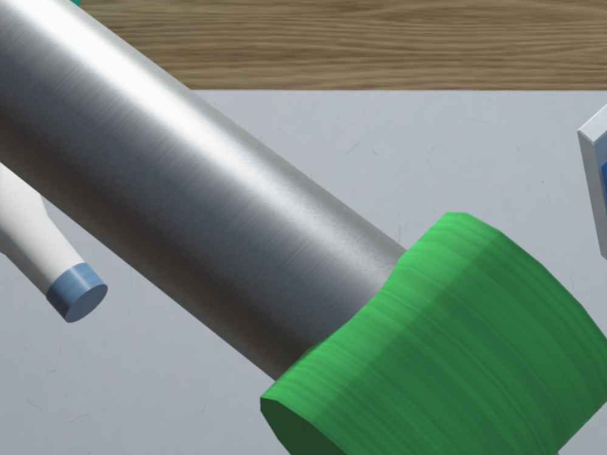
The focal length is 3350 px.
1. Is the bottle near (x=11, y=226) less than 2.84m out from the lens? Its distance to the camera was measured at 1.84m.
yes
